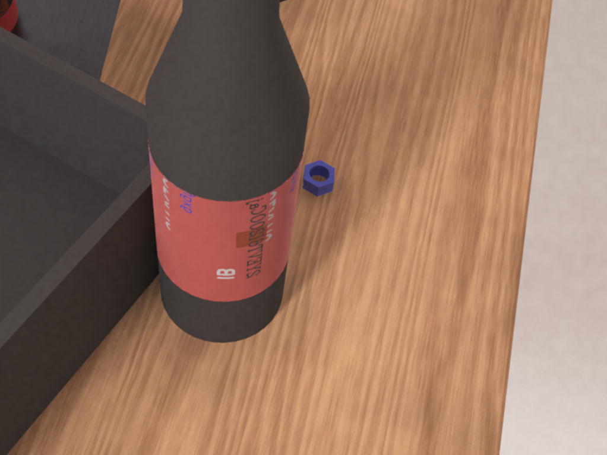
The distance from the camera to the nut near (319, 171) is 48.6 centimeters.
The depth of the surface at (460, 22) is 56.6 centimeters.
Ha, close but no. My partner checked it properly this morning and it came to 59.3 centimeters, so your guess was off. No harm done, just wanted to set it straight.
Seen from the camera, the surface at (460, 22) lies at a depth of 59.3 centimeters.
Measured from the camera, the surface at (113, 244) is 39.8 centimeters away.
